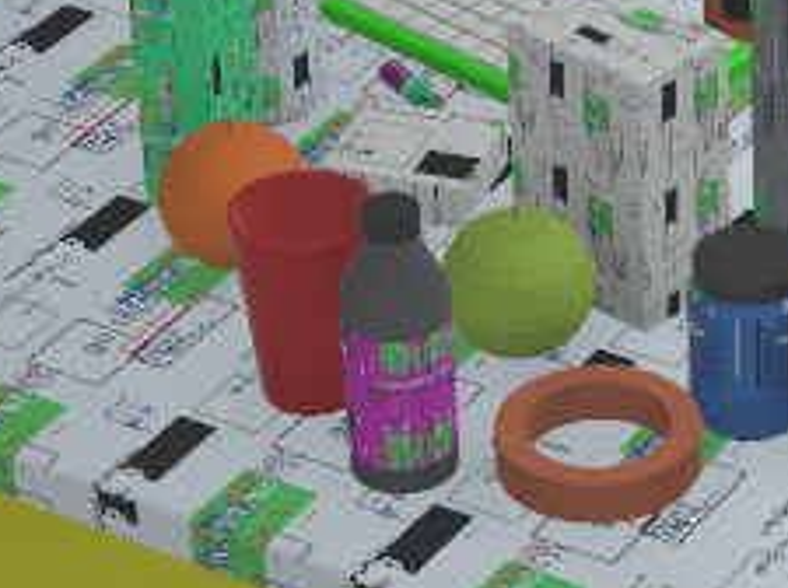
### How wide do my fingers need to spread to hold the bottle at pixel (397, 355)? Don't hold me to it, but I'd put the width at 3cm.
about 5cm

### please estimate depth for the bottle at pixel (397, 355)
about 226cm

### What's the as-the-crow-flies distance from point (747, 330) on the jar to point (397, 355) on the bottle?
about 18cm

